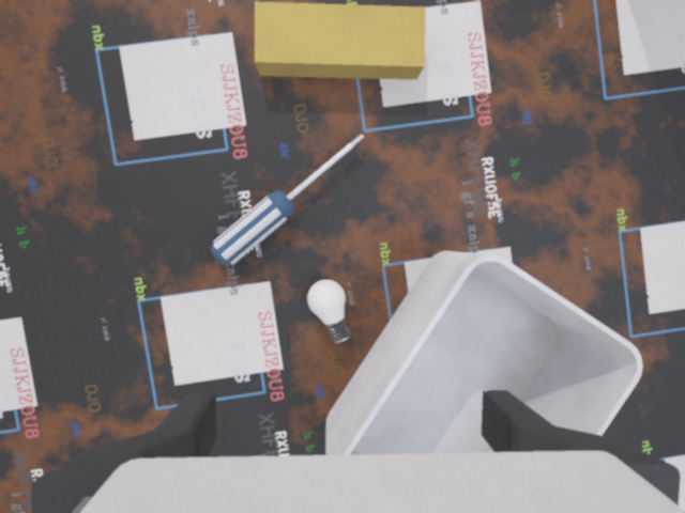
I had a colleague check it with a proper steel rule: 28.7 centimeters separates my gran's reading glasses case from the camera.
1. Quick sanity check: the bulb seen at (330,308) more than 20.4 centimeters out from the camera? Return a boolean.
True
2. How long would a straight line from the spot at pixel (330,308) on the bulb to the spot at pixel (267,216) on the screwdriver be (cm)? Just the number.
7.3
